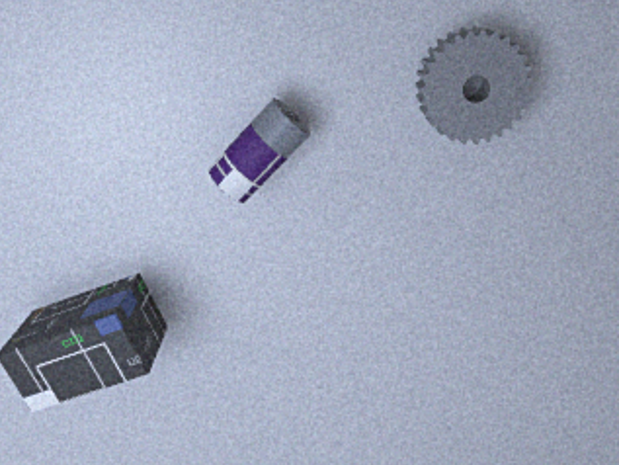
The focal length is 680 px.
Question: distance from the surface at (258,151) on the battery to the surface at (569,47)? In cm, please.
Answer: 16 cm

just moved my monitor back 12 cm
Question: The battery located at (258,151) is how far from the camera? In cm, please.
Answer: 34 cm

